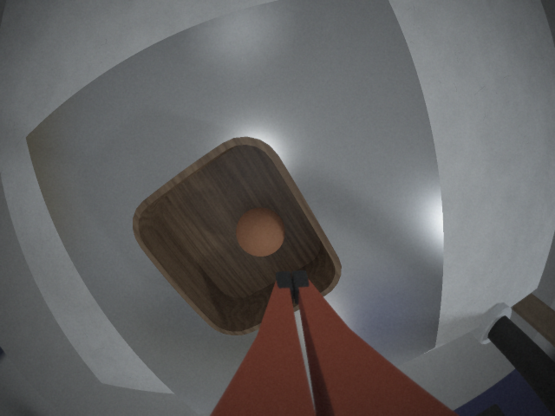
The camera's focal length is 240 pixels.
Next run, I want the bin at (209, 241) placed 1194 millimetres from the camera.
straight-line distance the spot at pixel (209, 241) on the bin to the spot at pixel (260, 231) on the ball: 66 millimetres
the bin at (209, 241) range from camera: 218 millimetres
